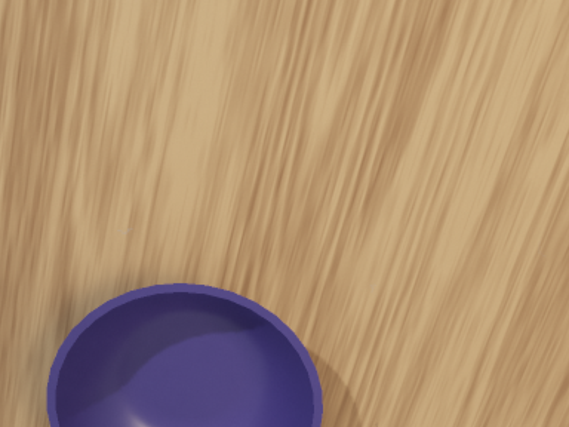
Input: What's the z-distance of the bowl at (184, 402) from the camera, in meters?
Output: about 0.228 m
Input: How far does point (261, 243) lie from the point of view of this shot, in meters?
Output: about 0.216 m
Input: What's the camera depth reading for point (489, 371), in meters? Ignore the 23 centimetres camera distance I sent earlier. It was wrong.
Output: about 0.234 m
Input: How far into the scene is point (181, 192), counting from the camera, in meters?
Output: about 0.209 m
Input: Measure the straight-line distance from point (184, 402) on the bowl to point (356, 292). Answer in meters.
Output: about 0.077 m
